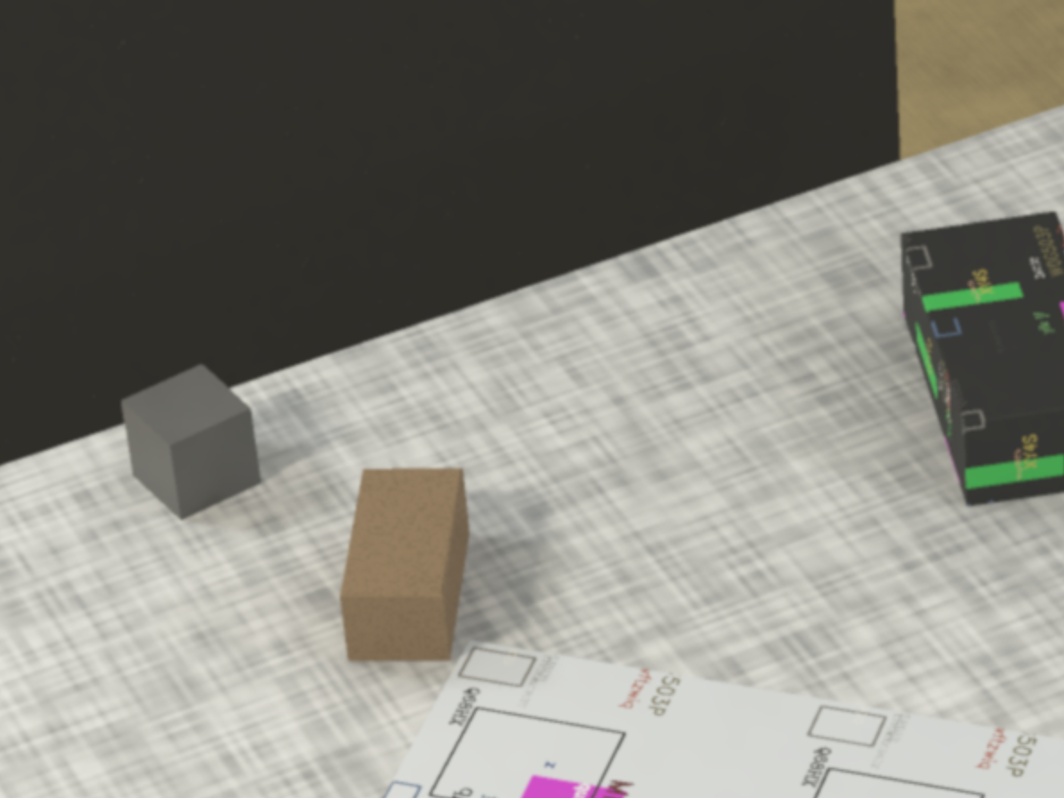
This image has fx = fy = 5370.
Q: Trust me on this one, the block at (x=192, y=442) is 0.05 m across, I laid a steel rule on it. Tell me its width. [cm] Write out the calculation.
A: True size ≈ 5.0 cm, as given
There's nothing to calculate: the width is 5.0 cm.
